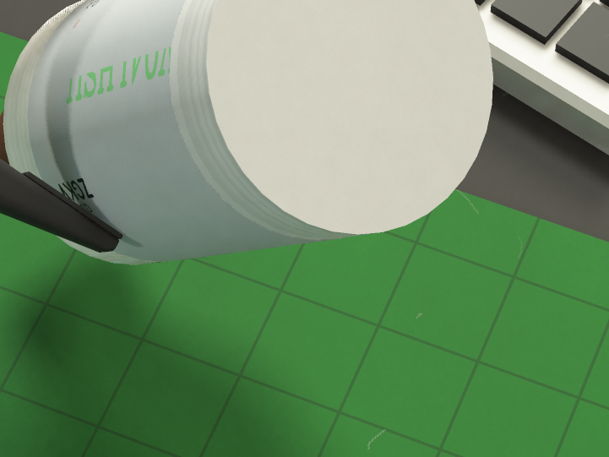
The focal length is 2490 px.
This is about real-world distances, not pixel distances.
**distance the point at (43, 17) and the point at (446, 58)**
Looks like 0.194 m.

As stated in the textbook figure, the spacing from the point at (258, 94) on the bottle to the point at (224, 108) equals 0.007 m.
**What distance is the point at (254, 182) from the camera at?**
The depth is 0.414 m.

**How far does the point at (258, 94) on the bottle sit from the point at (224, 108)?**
The answer is 0.007 m.

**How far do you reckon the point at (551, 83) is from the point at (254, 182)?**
0.173 m

